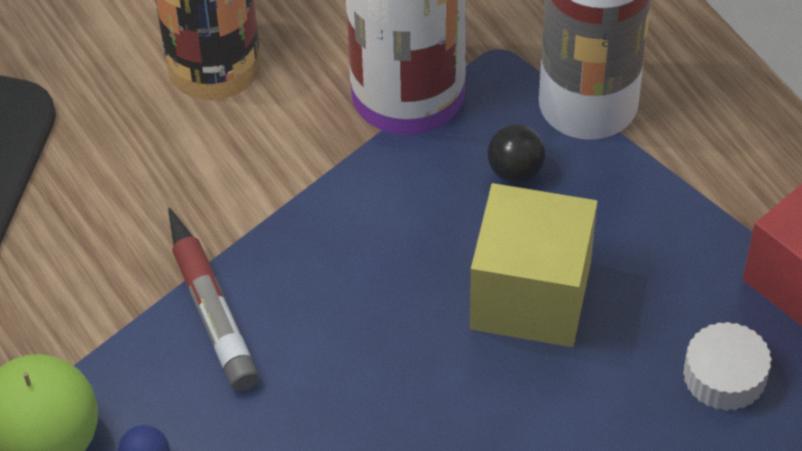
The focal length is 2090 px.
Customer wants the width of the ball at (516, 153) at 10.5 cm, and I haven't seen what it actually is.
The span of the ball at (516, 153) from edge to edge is 3.3 cm.
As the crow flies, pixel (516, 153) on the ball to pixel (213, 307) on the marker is 19.7 cm.
